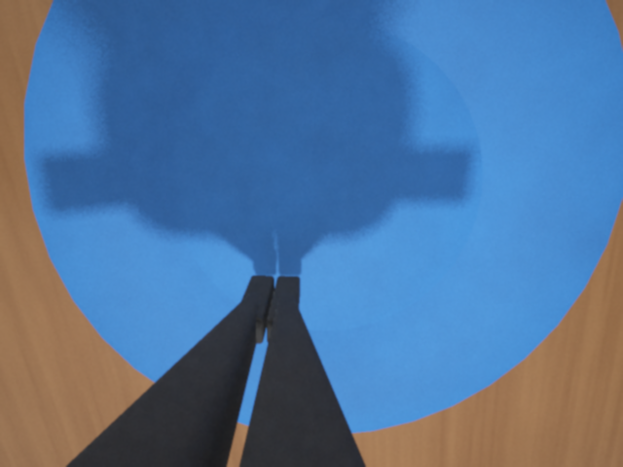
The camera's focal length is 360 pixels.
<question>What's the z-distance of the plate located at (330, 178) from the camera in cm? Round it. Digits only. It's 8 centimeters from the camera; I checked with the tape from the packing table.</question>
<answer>8</answer>
